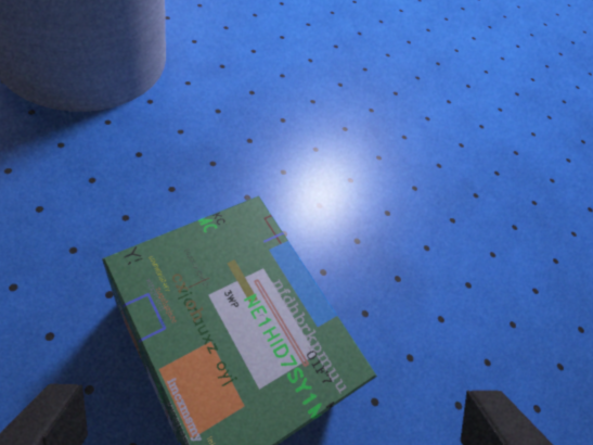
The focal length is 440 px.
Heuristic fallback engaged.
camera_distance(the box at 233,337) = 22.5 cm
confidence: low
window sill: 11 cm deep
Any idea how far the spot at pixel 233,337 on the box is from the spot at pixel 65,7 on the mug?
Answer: 14.5 cm
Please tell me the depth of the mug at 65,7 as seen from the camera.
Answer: 16.7 cm
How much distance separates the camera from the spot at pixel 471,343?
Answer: 20.2 cm
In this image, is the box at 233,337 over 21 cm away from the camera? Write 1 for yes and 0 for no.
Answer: 0
